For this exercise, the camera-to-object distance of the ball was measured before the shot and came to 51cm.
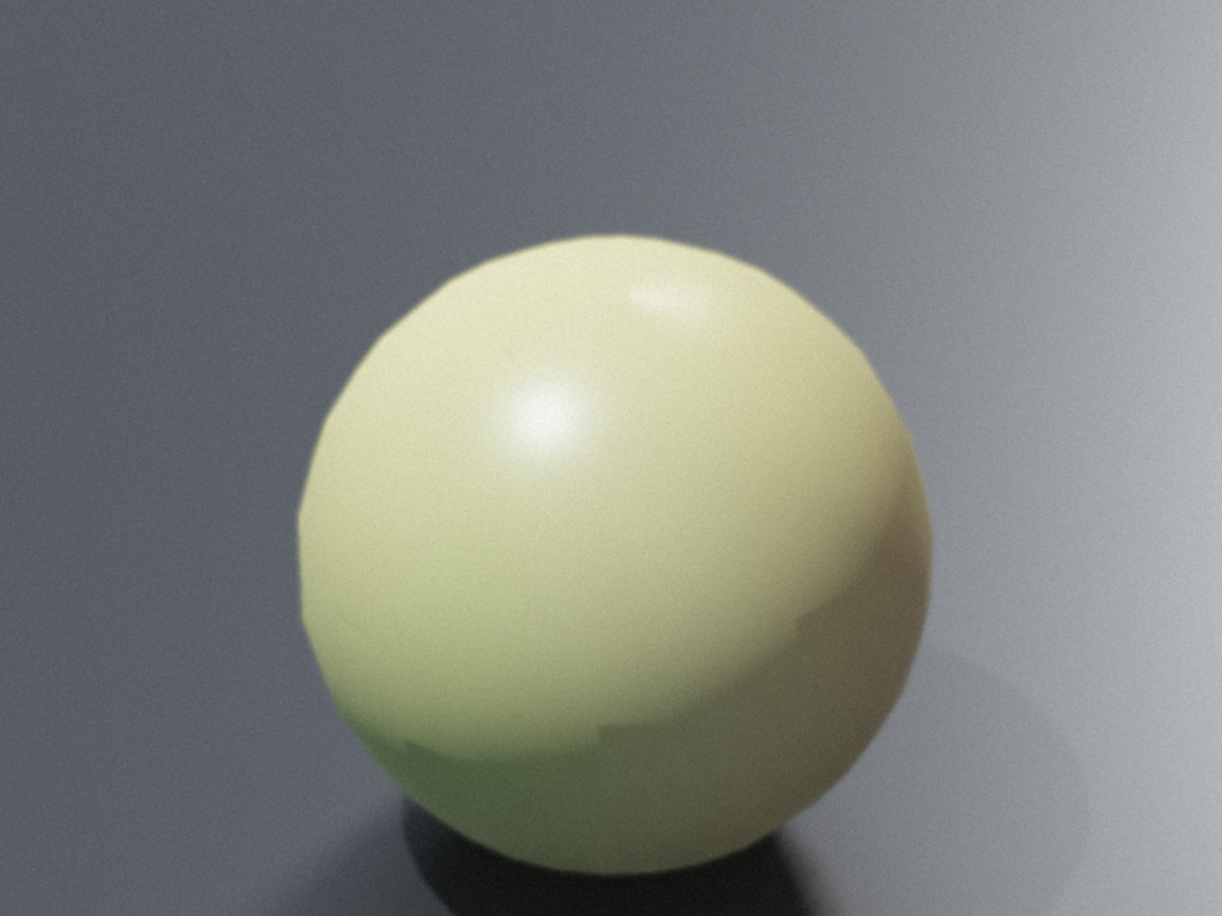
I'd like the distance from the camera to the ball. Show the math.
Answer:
Distance from the camera ≈ 51.0 cm (given)
So the depth is 51.0 cm.
